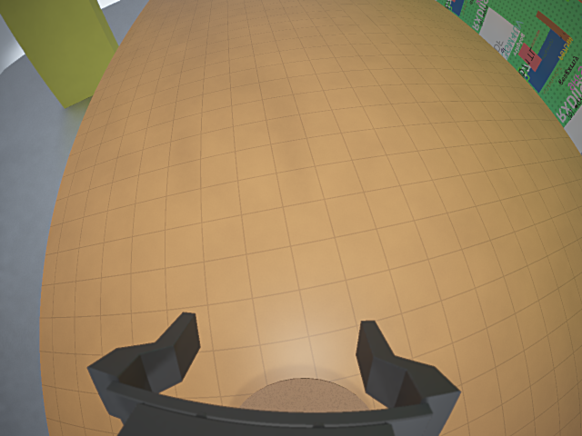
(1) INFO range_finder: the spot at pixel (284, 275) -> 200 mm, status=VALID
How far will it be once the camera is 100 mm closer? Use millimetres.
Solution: 100
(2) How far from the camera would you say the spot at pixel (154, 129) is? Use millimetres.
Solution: 278
